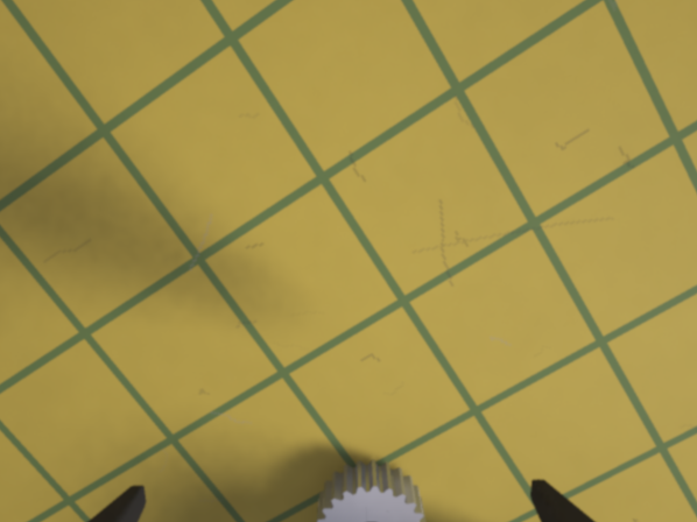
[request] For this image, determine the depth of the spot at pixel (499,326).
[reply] ~16.9 centimeters
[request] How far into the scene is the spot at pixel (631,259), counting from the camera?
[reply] ~16.3 centimeters
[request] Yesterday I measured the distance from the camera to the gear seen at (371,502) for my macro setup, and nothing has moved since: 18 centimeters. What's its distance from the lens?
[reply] 18 centimeters
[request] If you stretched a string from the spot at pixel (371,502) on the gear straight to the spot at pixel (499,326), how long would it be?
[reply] ~7.3 centimeters
